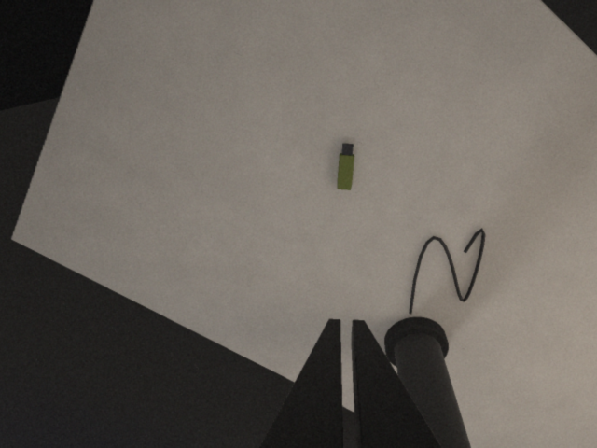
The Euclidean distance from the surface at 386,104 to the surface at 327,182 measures 10.9 cm.
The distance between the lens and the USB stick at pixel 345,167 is 41.5 cm.
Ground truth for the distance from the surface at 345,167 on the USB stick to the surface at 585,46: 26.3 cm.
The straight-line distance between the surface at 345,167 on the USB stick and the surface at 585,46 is 26.3 cm.
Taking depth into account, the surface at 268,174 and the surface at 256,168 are 1.5 cm apart.
